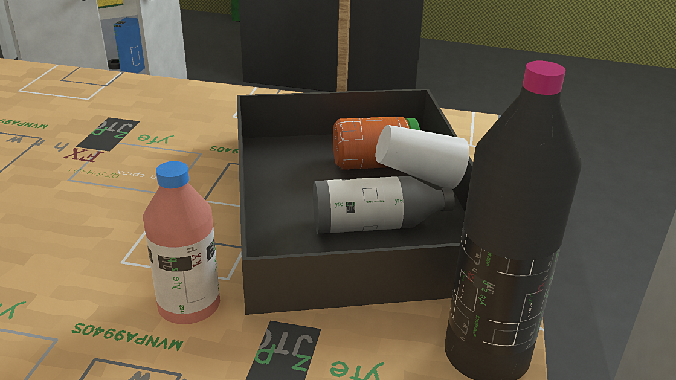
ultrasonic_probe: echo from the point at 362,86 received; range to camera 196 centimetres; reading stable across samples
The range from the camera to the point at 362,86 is 196 centimetres.
